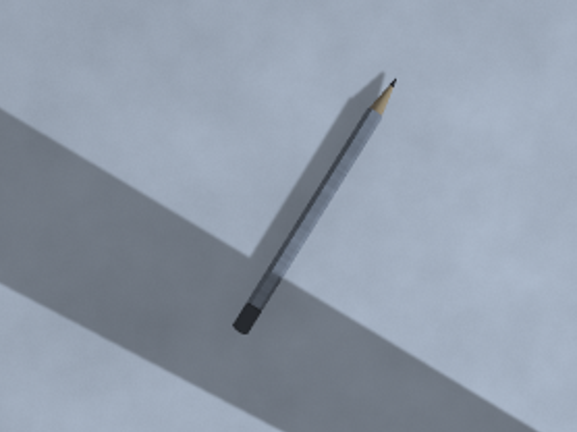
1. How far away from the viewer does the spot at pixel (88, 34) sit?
Around 34 cm.
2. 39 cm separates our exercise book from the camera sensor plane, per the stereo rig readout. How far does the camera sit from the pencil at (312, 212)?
34 cm, roughly.
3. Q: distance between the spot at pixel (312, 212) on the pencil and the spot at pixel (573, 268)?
Straight line: 13 cm.
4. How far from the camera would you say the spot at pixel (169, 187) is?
Estimated at 34 cm.
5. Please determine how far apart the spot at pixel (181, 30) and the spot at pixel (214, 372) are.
Around 16 cm, point to point.
